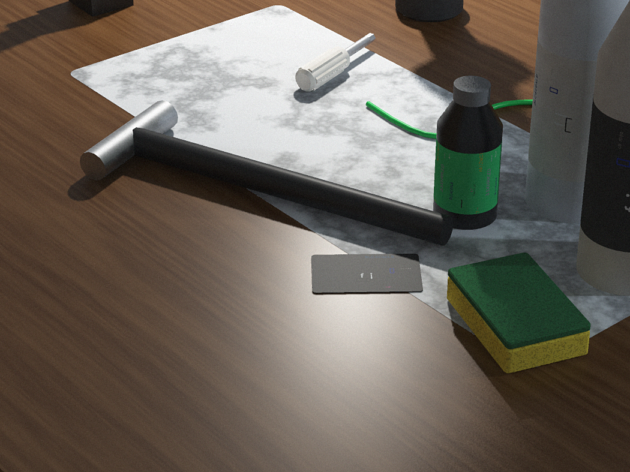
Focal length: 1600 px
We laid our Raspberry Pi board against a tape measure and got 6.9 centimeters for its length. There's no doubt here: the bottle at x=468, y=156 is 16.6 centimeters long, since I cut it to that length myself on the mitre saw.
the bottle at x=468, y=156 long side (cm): 16.6
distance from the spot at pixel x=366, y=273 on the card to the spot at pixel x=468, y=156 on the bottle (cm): 16.4
